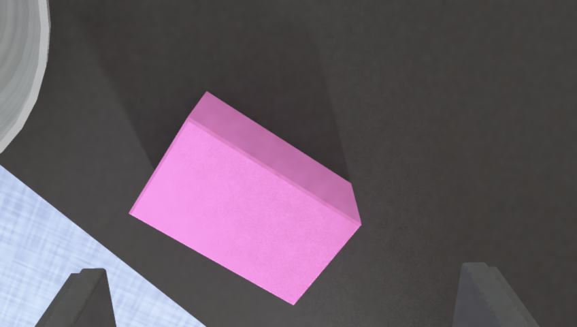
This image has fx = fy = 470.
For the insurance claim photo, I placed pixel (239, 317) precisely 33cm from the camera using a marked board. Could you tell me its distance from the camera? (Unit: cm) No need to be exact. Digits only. 33
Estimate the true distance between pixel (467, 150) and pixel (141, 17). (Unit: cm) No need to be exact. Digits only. 20
